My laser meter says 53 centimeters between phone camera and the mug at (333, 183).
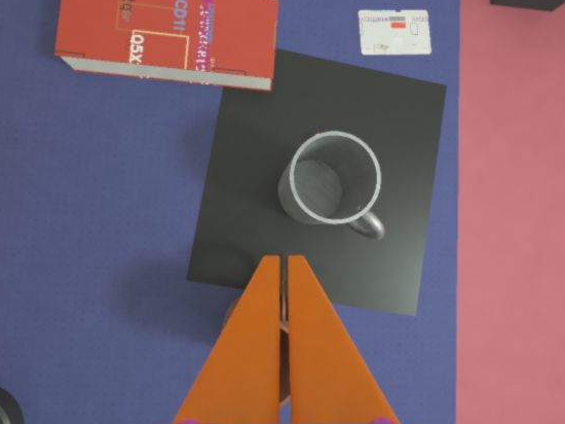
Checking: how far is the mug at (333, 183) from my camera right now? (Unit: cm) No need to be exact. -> 53 centimeters
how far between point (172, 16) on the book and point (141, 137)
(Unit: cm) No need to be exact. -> 18 centimeters
